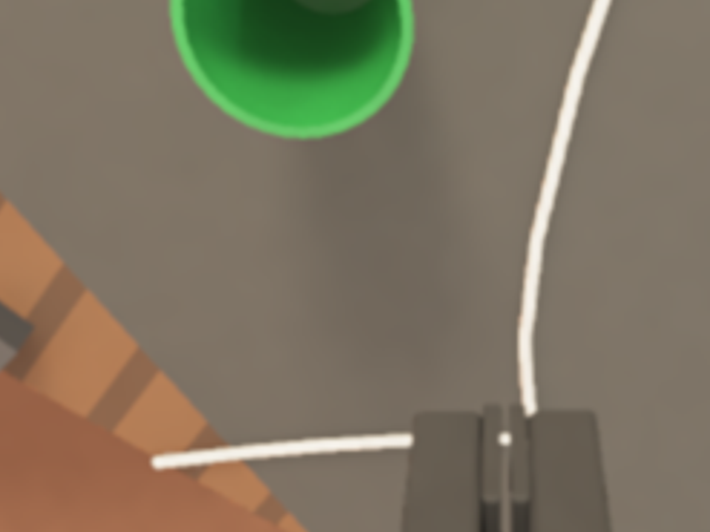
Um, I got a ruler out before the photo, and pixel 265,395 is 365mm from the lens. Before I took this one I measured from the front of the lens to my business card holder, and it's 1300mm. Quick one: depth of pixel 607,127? 316mm.
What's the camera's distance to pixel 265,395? It's 365mm.
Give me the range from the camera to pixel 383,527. Depth: 385mm.
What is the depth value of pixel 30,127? That's 332mm.
